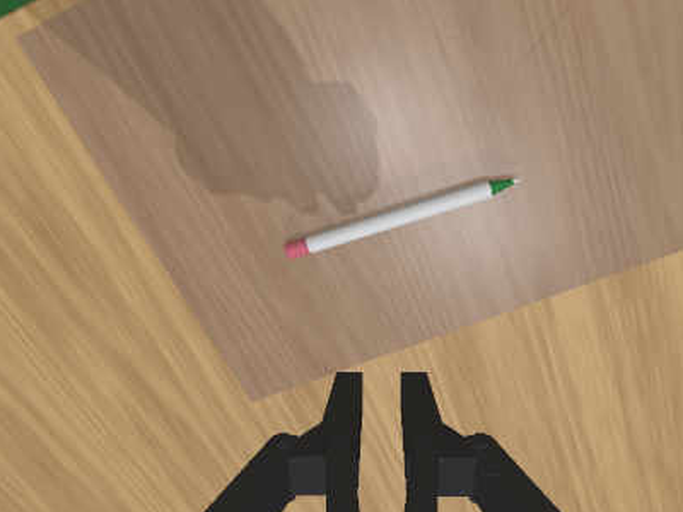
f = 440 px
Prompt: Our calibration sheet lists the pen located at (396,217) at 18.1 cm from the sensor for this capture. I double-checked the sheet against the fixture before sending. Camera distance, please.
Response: 18.1 cm

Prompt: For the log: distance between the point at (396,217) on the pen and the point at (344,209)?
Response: 2.4 cm

